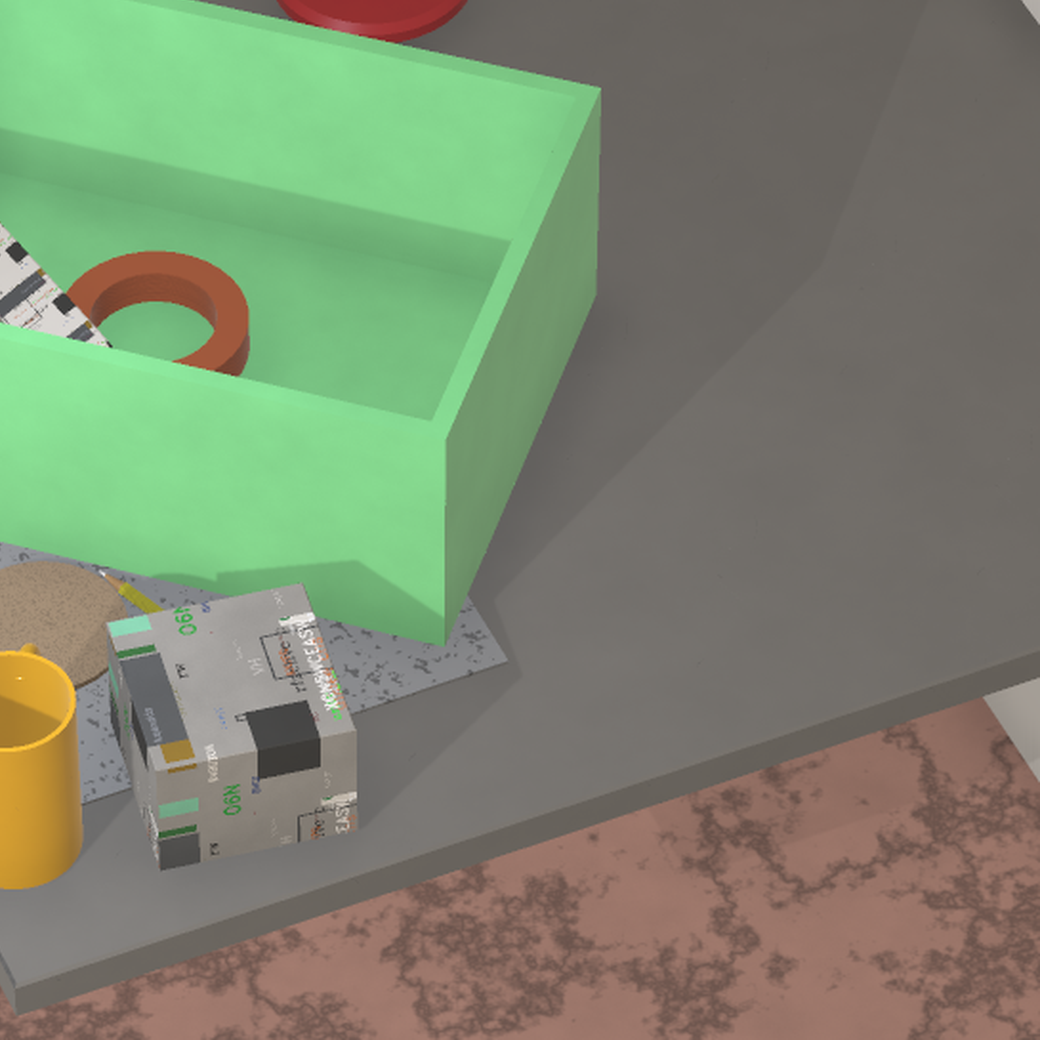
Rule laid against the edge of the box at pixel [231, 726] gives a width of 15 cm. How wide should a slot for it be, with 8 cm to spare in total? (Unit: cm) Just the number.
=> 23
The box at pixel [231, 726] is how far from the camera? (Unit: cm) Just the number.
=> 430
